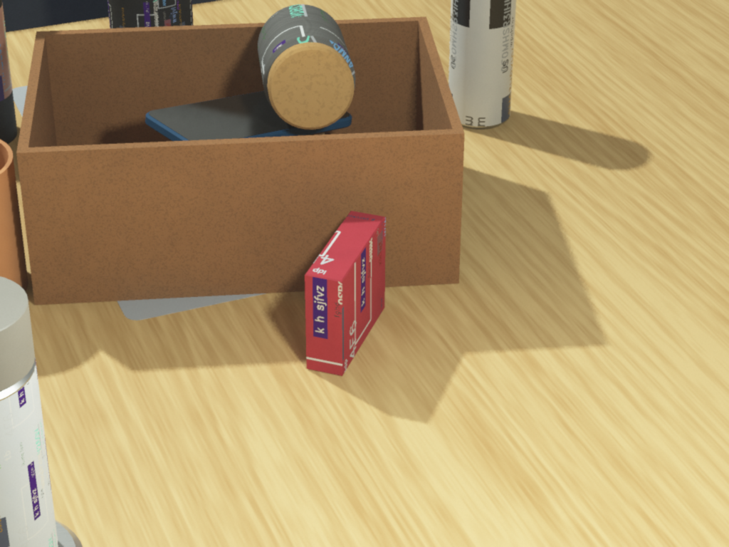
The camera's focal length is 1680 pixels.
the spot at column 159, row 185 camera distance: 113.9 cm.
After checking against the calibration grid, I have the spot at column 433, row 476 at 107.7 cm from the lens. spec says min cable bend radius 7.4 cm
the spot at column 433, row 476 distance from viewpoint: 107.7 cm.
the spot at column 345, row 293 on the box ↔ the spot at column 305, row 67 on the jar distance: 19.3 cm.
